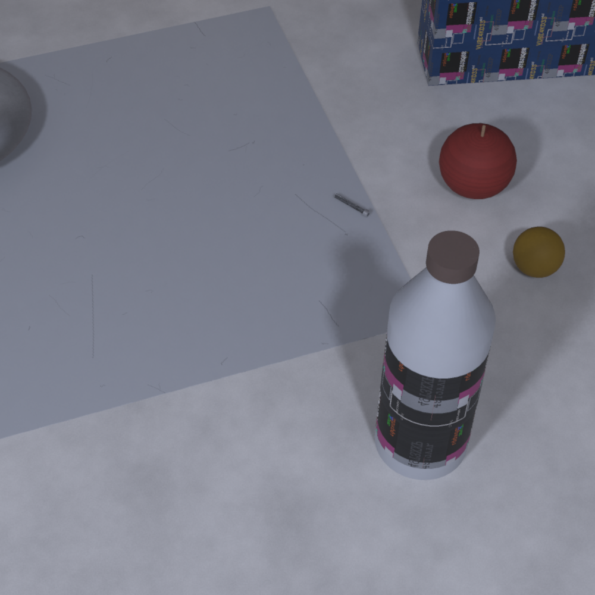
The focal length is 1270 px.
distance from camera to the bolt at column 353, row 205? 103.2cm
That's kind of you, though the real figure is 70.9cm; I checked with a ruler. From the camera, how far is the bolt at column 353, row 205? 70.9cm
